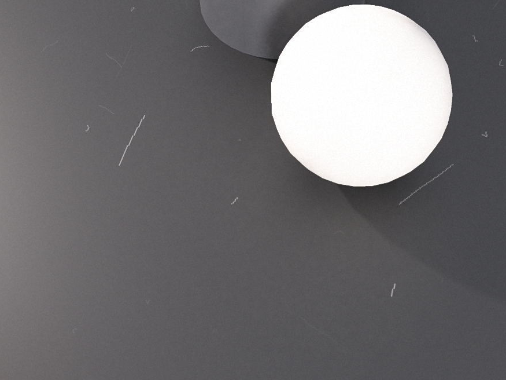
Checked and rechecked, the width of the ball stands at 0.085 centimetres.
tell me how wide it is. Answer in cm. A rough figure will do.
0.085 centimetres can't be right. It looks like about 6 centimetres.
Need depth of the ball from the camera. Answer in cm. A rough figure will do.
29 centimetres
